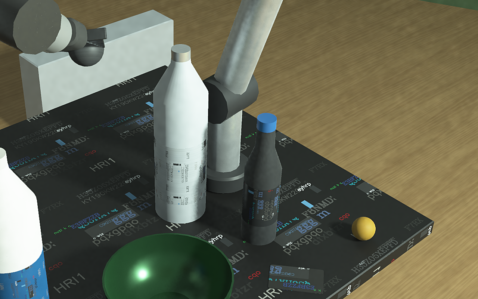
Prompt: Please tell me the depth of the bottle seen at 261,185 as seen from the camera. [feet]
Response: 4.1

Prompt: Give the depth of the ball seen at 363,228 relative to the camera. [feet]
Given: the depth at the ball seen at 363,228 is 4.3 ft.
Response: 4.3

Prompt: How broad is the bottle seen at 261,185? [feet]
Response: 0.2

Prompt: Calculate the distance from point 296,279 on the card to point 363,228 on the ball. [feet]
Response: 0.5

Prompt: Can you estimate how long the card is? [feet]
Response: 0.3

